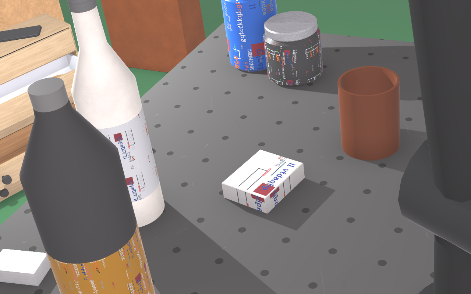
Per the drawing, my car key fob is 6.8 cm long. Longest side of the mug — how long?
12.6 cm

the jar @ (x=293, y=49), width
8.7 cm

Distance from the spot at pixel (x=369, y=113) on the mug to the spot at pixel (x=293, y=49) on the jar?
23.1 cm

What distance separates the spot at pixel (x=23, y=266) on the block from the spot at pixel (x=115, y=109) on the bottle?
21.7 cm

